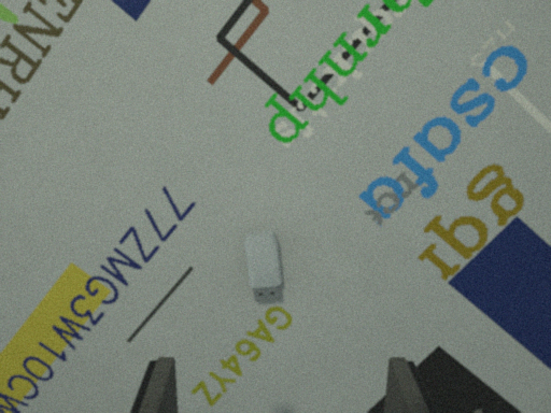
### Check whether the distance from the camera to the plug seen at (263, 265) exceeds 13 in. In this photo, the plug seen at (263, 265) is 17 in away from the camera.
yes

